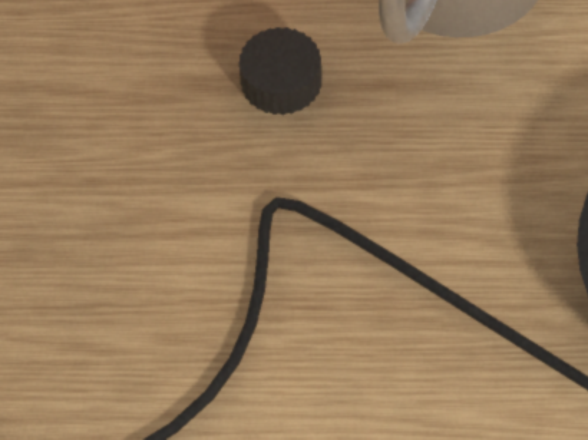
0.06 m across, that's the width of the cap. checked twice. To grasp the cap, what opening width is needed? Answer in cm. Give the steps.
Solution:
Physical size ≈ 6.0 cm (your figure)
No estimate is needed, so the answer is 6.0 cm.
